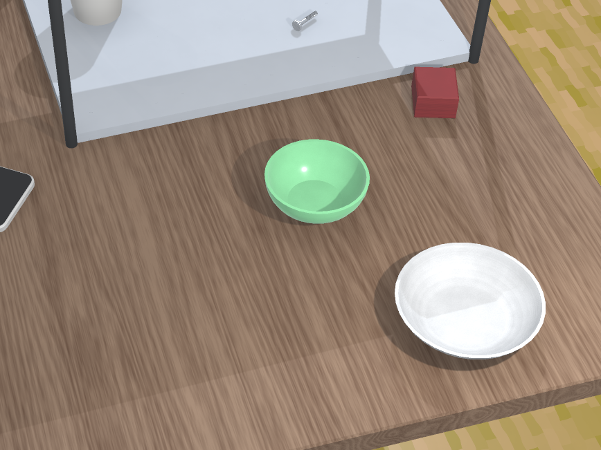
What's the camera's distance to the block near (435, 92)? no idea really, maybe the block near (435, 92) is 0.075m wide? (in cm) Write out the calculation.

Actual size ≈ 4.6 cm
Edges: (412, 92), (458, 92)
Size in the image = 458 − 412 = 46 px
Focal length ≈ 1270 px
Depth = focal length × actual size ÷ size in the image = 1270 × 4.6 ÷ 46 = 127.0 cm
